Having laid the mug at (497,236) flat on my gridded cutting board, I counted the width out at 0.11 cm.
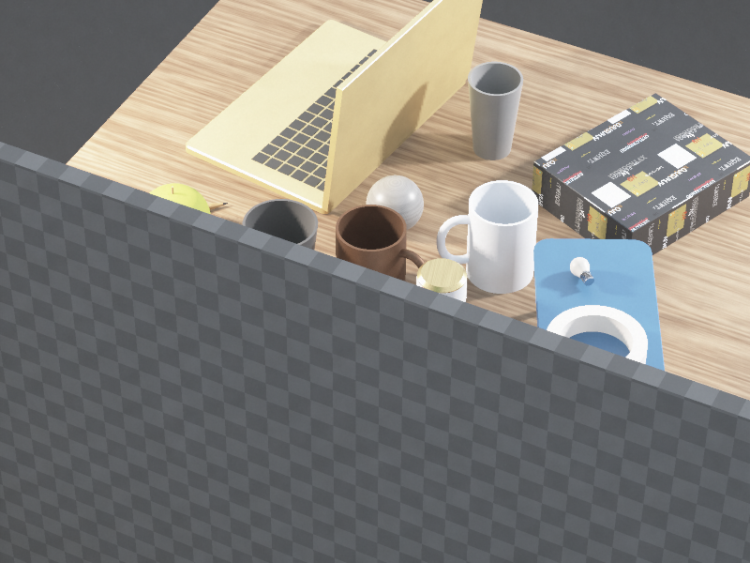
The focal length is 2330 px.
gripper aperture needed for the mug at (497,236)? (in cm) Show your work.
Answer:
0.11 cm can't be right, so I'll go by the picture.
Distance from the camera ~ 261.0 cm
Opposite edges: (437, 232), (536, 239)
Size in the image = sqrt((536 - 437)**2 + (239 - 232)**2) = 99 px
Real size = distance from the camera * size in the image / focal length = 261.0 * 99 / 2330 = 11.1 cm
